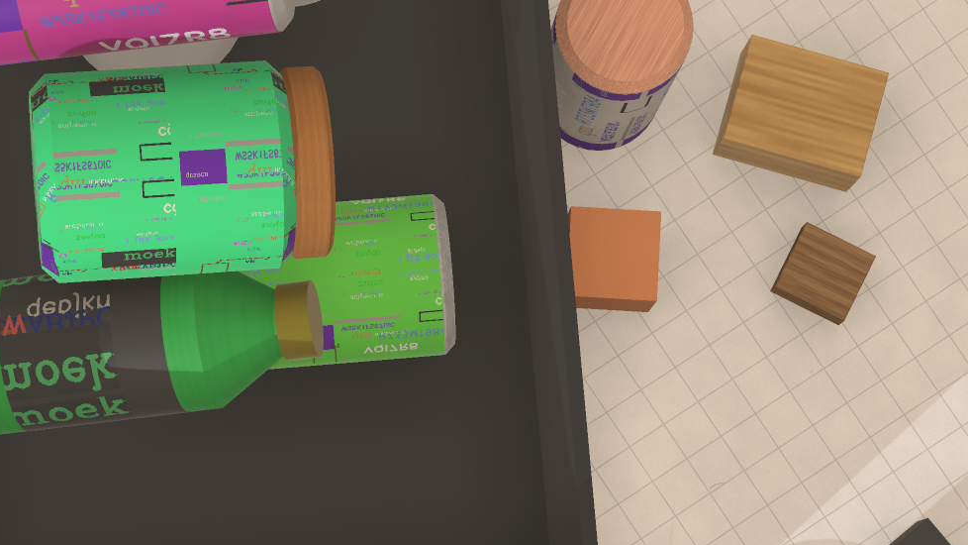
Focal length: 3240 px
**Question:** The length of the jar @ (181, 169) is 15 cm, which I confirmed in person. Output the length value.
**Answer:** 15 cm.

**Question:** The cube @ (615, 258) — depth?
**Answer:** Around 181.1 cm.

